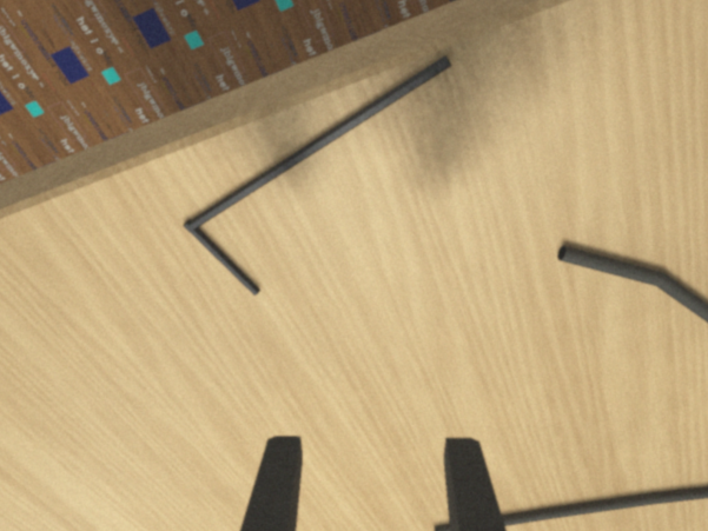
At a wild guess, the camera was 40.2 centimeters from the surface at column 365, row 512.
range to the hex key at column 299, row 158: 15.2 centimeters
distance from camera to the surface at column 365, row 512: 26 centimeters
